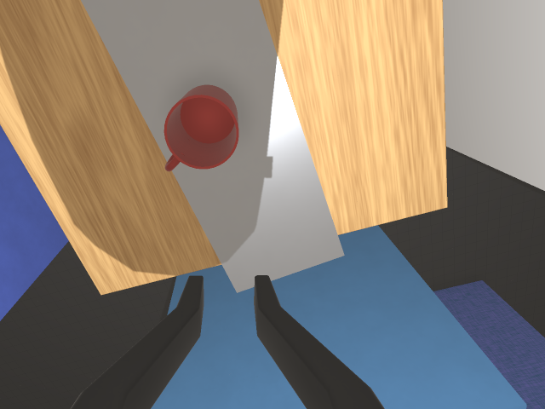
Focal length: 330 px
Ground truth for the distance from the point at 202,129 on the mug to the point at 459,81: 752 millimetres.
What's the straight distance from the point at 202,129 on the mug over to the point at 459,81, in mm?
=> 752 millimetres
